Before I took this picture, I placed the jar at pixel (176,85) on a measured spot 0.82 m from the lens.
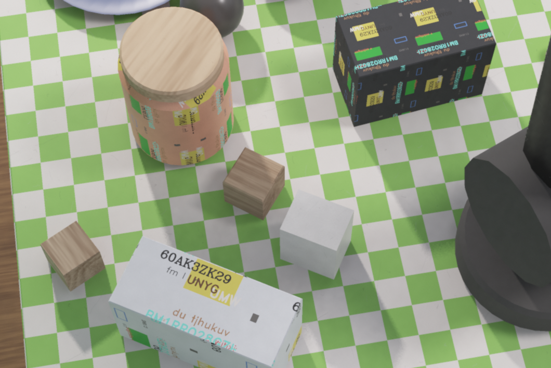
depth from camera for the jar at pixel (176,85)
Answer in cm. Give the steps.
Distance from the camera = 82.0 cm, as given
There's nothing to calculate: the depth is 82.0 cm.
